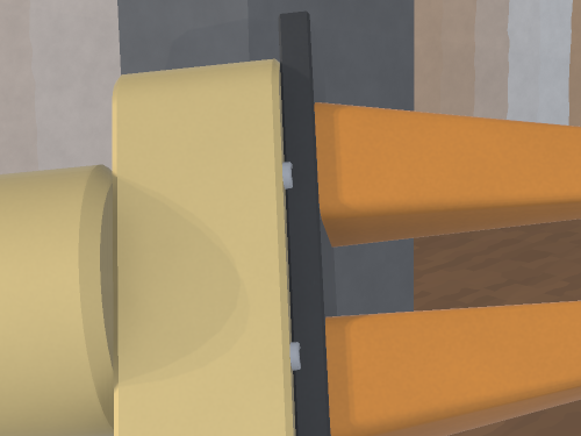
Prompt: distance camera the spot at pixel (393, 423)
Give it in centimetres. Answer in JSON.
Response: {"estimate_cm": 29}

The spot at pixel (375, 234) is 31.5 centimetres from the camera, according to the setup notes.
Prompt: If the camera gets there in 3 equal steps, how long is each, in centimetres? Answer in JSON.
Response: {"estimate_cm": 10.5}

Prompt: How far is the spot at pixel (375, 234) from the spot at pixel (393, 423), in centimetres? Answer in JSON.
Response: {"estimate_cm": 4.1}

